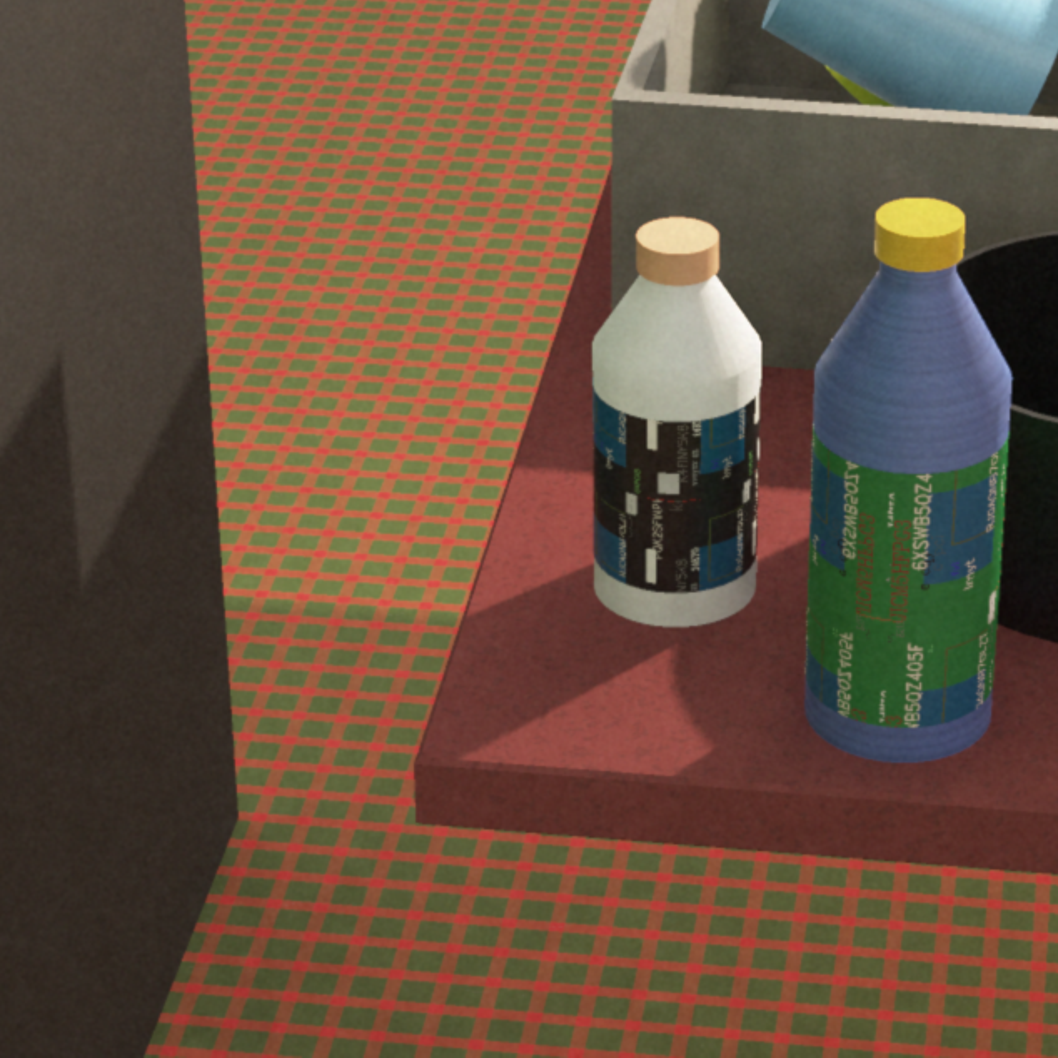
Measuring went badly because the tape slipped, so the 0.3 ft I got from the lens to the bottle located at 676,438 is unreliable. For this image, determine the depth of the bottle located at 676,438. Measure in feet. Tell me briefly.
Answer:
Roughly 4.3 ft.
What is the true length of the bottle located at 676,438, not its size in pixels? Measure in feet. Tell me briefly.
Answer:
It comes to about 0.5 ft.
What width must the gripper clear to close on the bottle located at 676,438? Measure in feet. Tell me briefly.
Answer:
I'd say 0.2 ft.
